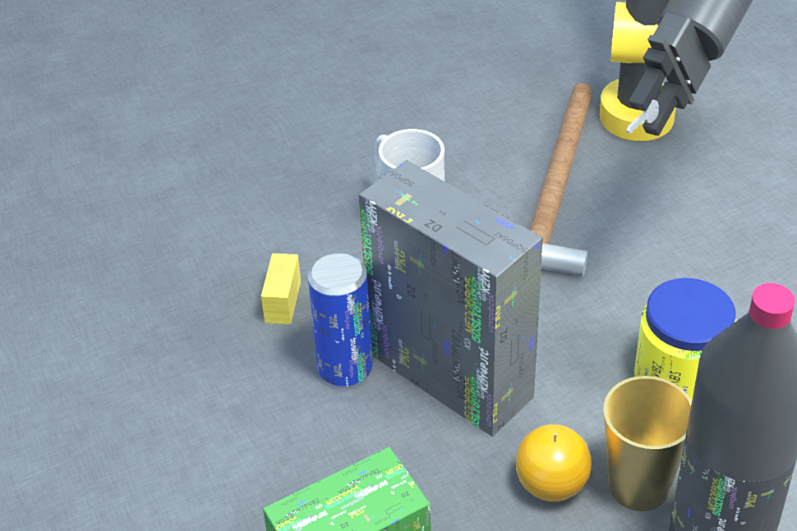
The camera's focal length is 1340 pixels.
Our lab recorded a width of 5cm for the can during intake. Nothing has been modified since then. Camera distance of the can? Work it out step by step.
Physical span = 5.0 cm (as stated)
Opposite edges: (313, 322), (369, 317)
Span in pixels = sqrt((369 - 313)**2 + (322 - 317)**2) = 56 px
Depth = focal length * physical span / span in pixels = 1340 * 5.0 / 56 = 119.6 cm
